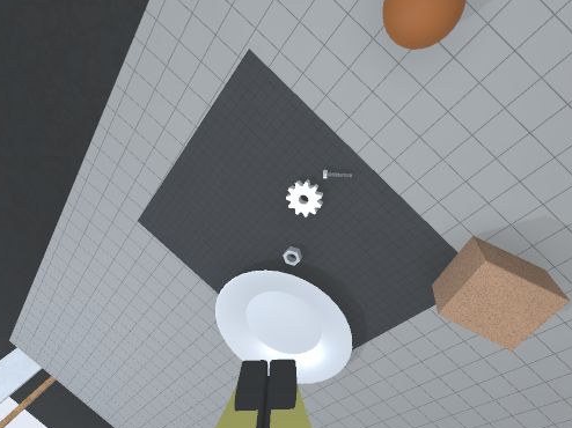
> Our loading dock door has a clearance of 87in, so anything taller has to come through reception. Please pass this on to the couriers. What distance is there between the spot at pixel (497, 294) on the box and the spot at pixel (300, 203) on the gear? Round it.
8in
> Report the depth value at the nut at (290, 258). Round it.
15in
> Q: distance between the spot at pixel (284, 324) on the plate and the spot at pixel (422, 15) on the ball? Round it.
15in
